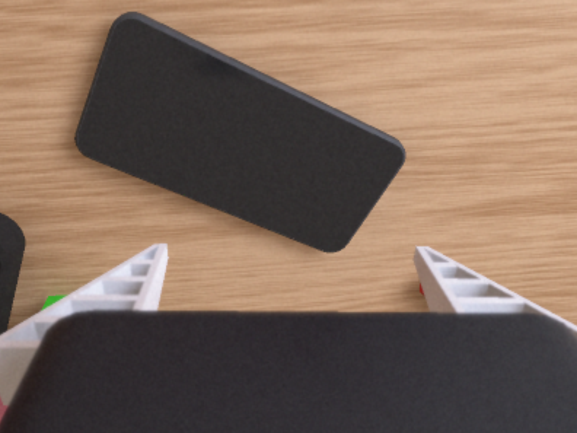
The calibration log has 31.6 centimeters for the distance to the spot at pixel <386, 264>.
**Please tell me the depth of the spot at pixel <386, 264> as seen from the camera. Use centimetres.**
31.6 centimeters

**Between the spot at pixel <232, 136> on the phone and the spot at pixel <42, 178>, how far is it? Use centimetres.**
about 10.6 centimeters

